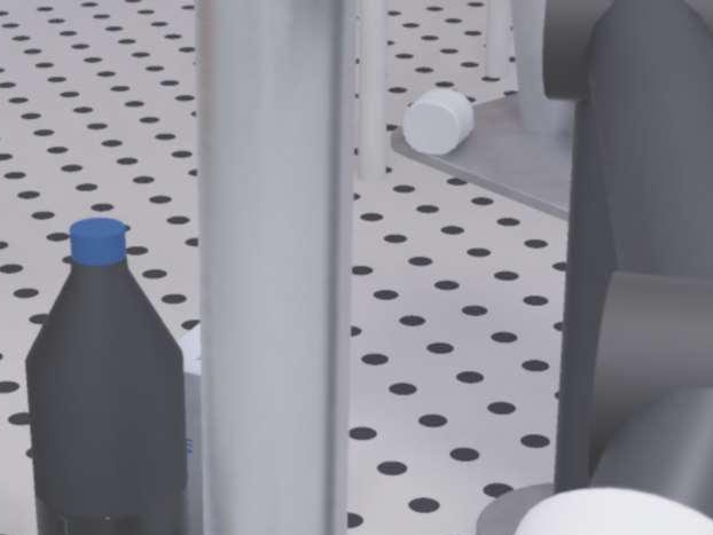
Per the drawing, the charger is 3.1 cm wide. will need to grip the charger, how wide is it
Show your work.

Physical size ≈ 3.1 cm (your figure)
Answer: 3.1 cm
